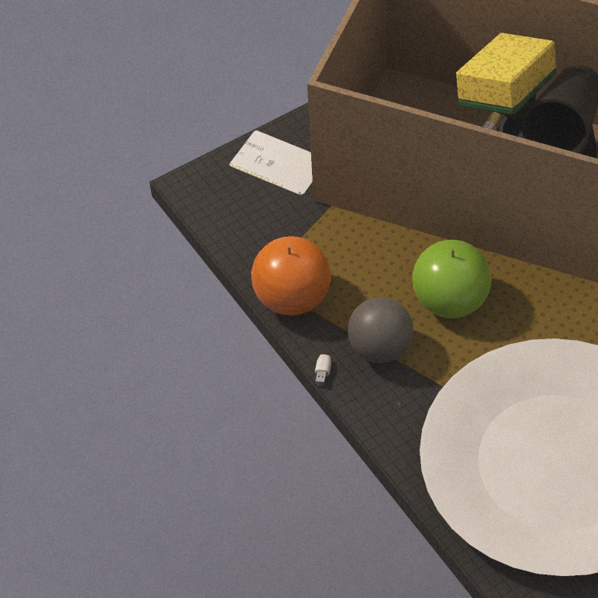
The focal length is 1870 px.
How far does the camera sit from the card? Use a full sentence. The card is at a depth of 6.2 feet.
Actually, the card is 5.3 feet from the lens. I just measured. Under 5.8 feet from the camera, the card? yes
